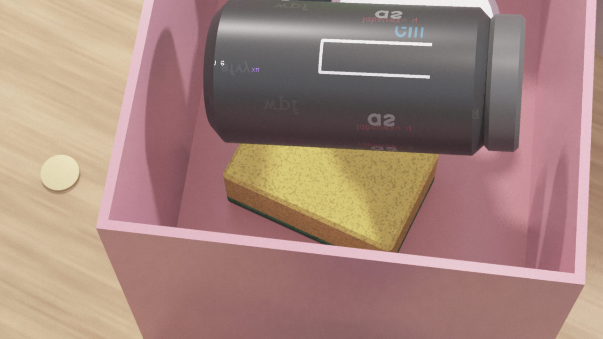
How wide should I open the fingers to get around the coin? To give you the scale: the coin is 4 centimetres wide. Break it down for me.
True size = 4.0 cm, as given
There's nothing to calculate: the width is 4.0 cm.
